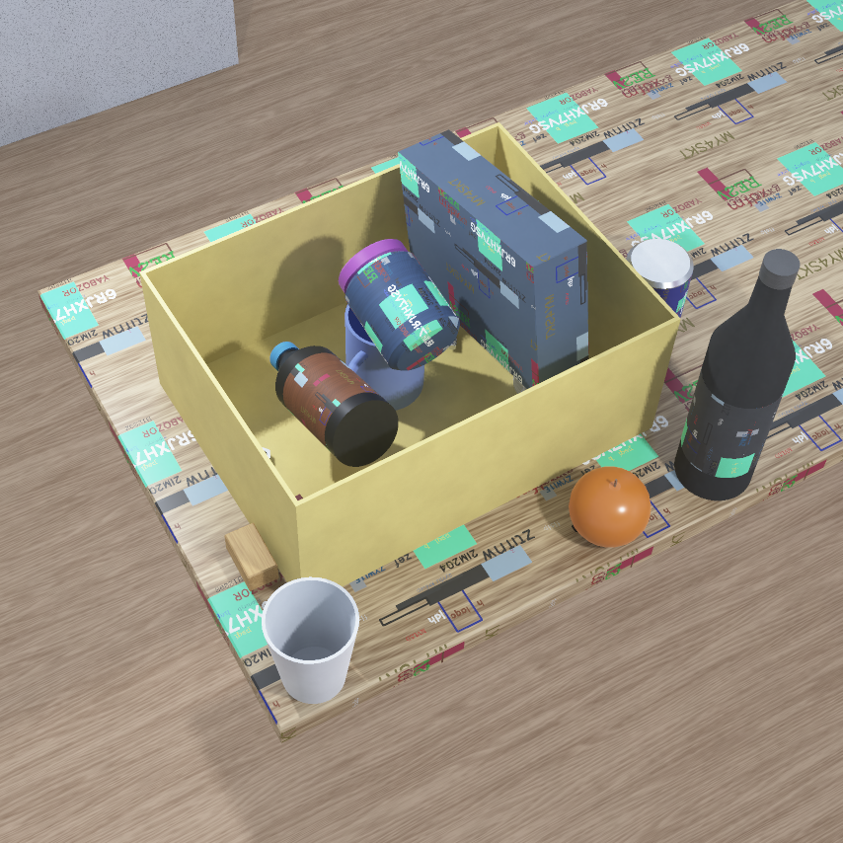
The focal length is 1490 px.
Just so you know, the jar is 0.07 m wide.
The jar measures 0.07 m across.
